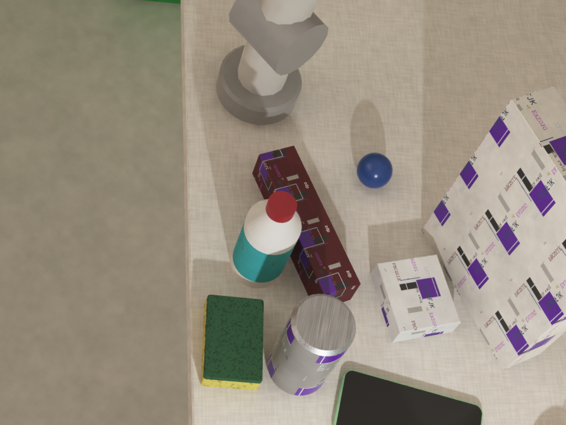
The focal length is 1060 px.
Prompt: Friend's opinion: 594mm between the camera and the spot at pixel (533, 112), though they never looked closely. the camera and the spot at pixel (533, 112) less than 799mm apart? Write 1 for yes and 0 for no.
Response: 0

